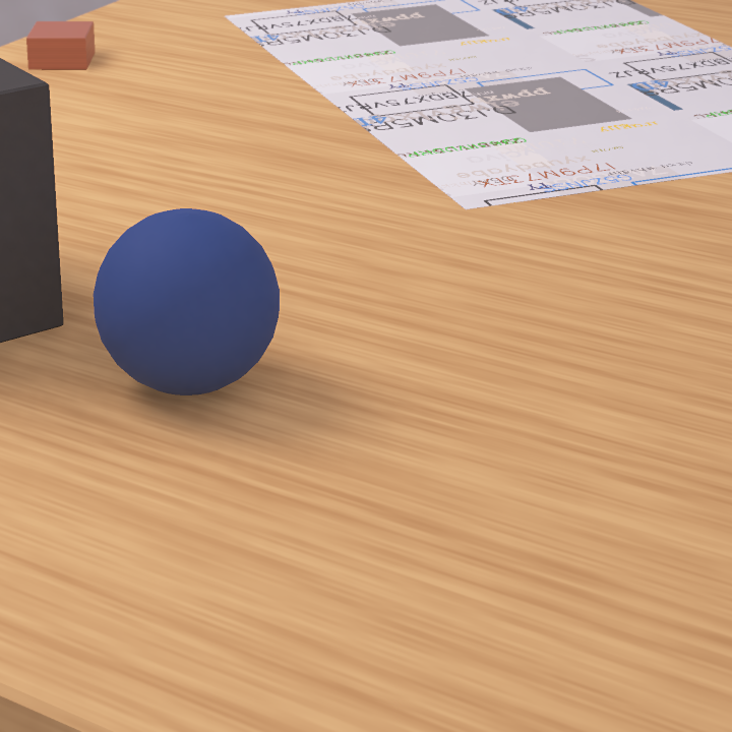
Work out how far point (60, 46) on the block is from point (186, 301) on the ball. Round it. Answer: 37 cm
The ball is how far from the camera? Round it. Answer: 50 cm
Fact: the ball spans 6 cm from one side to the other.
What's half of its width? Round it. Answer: 3 cm
